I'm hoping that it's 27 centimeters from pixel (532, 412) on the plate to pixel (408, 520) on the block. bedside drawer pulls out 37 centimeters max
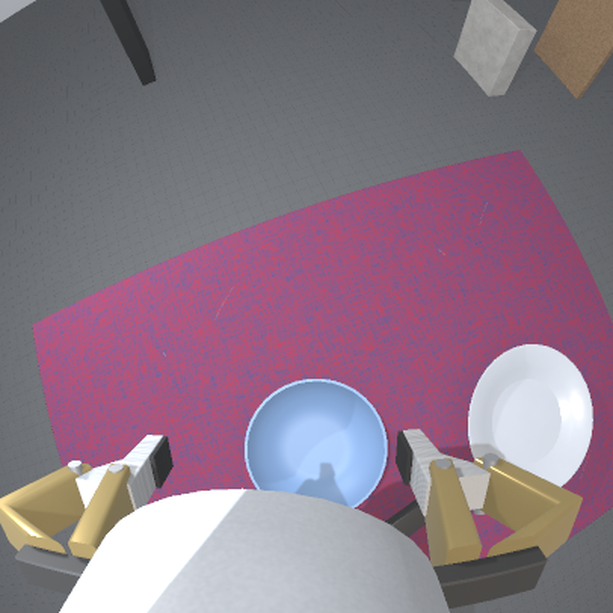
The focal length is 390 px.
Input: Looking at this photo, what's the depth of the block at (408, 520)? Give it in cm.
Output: 37.8 centimeters
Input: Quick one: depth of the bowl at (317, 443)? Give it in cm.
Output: 42.7 centimeters
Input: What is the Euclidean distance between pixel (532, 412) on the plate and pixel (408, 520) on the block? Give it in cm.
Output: 21 centimeters
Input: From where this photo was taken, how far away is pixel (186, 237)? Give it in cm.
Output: 148.7 centimeters
